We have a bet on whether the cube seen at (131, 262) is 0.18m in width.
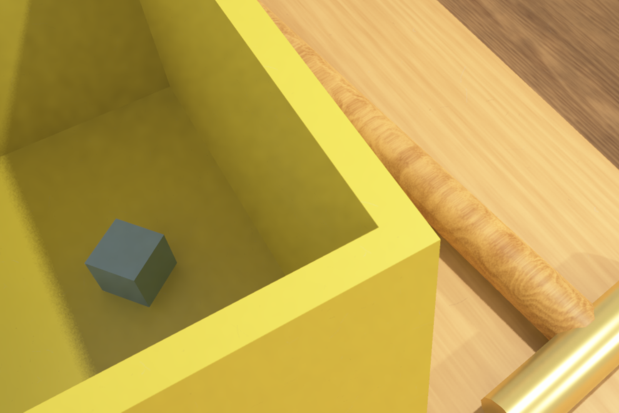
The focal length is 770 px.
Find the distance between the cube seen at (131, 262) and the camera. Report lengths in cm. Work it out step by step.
True span ≈ 3.5 cm
Opposite edges: (99, 241), (164, 282)
Apparent span = √((164 - 99)² + (282 - 241)²) = 77 px
Depth = focal length · true span / apparent span = 770 · 3.5 / 77 = 35.0 cm
